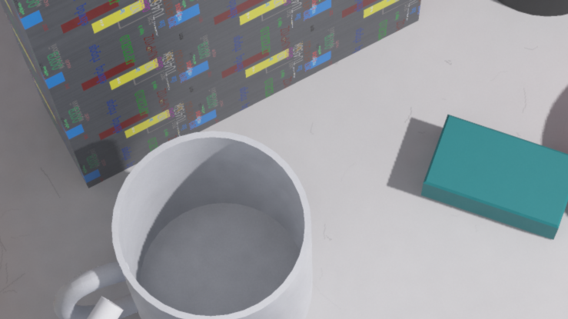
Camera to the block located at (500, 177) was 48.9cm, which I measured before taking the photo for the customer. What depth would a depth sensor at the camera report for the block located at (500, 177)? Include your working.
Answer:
Distance from the camera = 48.9 cm (as stated)
There's nothing to calculate: the depth is 48.9 cm.
